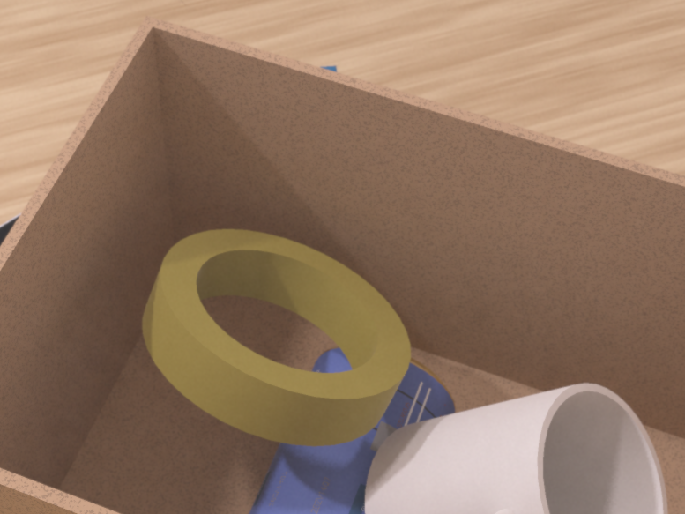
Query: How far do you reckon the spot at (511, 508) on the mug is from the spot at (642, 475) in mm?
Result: 75
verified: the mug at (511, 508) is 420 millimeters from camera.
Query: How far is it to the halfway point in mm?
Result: 210
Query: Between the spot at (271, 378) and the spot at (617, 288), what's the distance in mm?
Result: 153
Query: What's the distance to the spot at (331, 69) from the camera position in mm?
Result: 625
